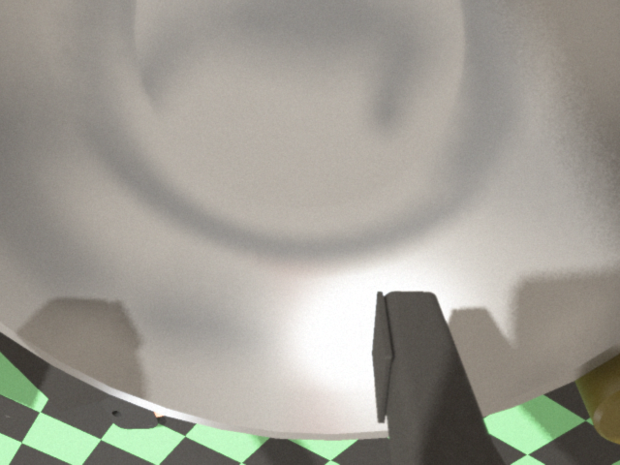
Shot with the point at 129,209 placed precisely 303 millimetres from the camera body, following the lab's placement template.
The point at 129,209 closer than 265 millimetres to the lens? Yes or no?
no
